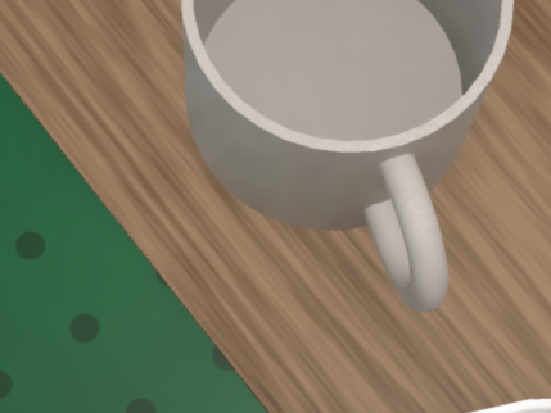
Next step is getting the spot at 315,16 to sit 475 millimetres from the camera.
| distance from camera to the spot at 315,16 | 506 millimetres |
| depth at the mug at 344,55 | 502 millimetres |
